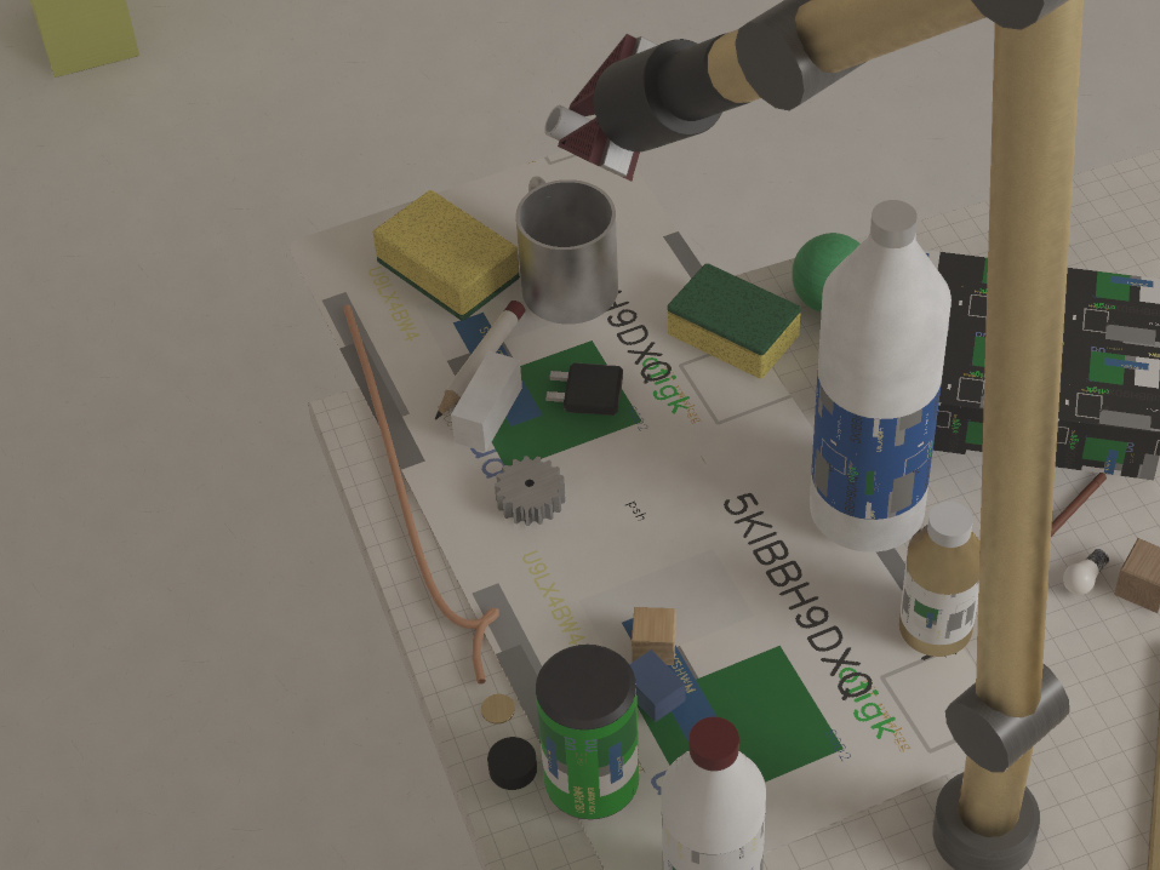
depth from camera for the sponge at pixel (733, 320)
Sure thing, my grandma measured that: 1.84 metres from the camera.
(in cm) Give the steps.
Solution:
Distance from the camera ~ 184.0 cm, as given
No estimate is needed, so the answer is 184.0 cm.
